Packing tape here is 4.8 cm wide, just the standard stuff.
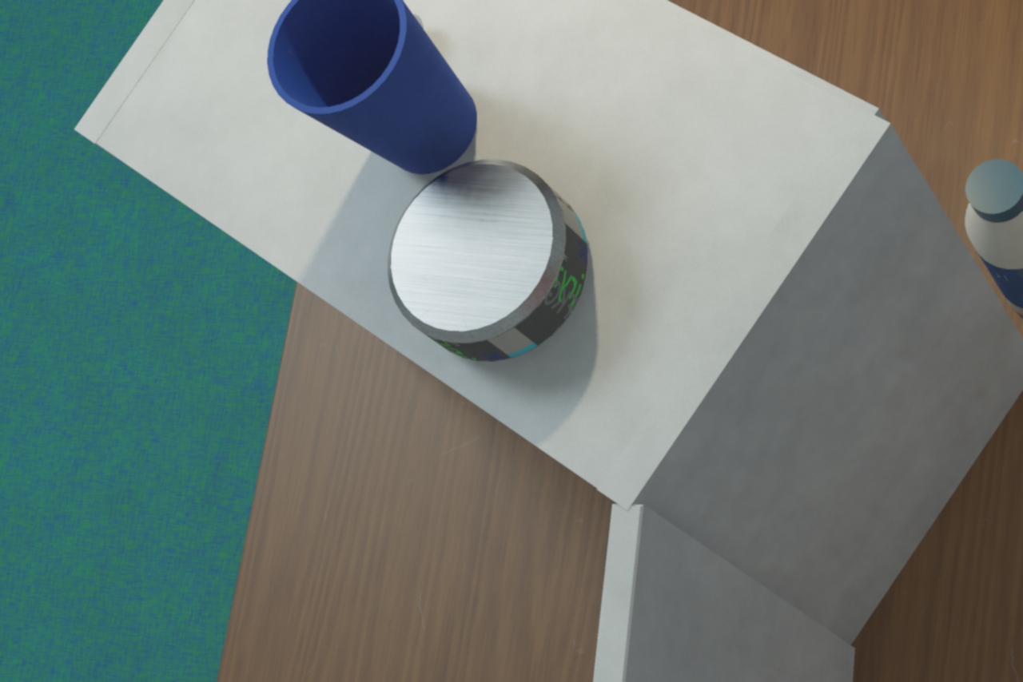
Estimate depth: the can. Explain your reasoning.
Real size ≈ 8.7 cm
Endpoints: (417, 194), (558, 329)
Apparent size = √((558 − 417)² + (329 − 194)²) = 195 px
Focal length ≈ 2020 px
Depth = focal length × real size ÷ apparent size = 2020 × 8.7 ÷ 195 = 90.1 cm
